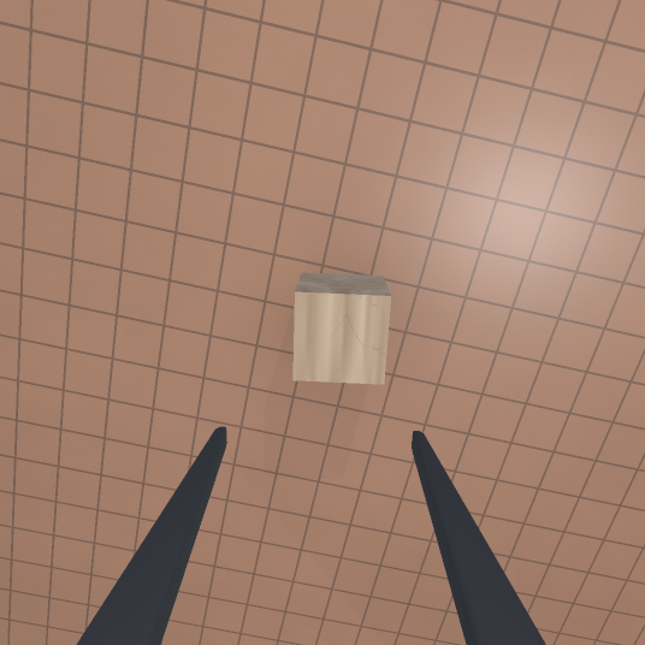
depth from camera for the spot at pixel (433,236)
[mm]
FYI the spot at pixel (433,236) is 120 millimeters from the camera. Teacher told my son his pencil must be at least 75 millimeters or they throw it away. 120 millimeters
